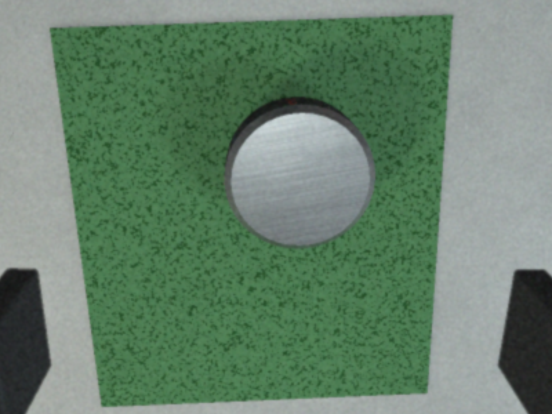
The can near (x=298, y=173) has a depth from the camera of 31.2 cm.
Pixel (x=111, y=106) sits 32.8 cm from the camera.
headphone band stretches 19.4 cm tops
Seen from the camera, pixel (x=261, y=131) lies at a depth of 30.3 cm.
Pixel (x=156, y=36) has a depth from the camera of 31.6 cm.
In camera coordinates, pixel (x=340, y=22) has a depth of 31.8 cm.
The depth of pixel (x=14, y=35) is 31.3 cm.
